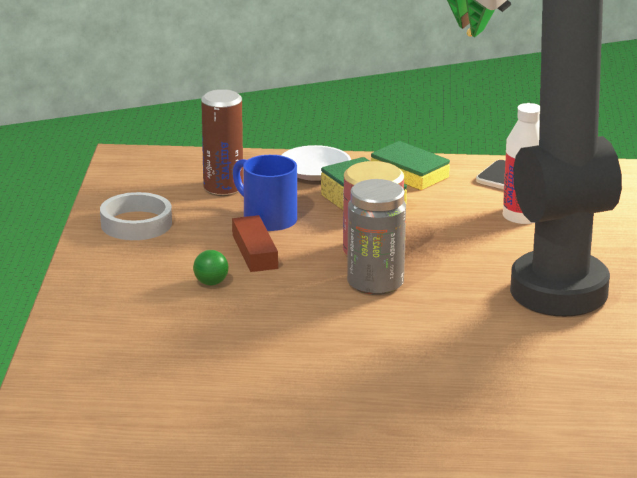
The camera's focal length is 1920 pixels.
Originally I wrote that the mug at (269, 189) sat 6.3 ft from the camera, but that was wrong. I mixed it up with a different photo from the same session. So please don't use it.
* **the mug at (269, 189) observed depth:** 8 ft
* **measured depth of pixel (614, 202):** 7.3 ft
